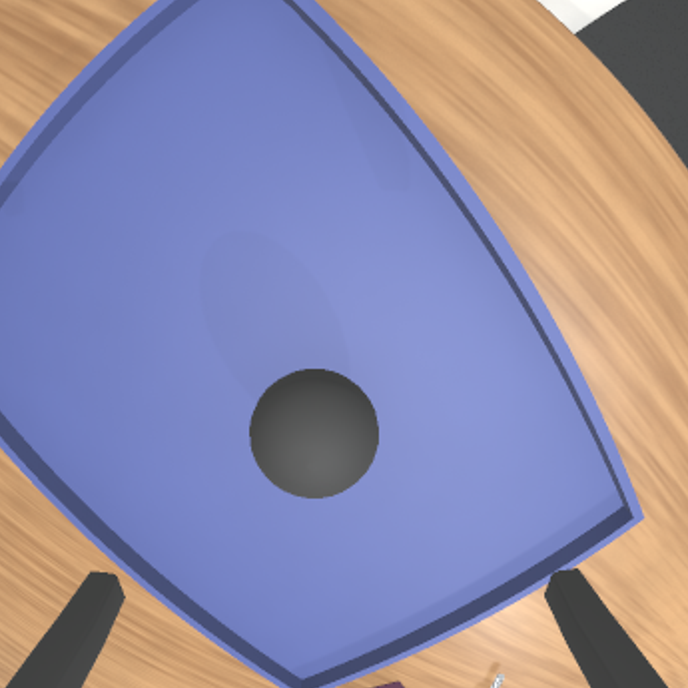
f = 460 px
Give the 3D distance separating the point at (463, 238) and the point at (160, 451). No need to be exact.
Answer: roughly 13 centimeters
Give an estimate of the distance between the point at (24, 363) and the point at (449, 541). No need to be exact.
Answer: roughly 19 centimeters
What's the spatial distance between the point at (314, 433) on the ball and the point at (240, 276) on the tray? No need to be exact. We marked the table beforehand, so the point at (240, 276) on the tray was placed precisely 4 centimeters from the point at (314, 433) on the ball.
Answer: 4 centimeters
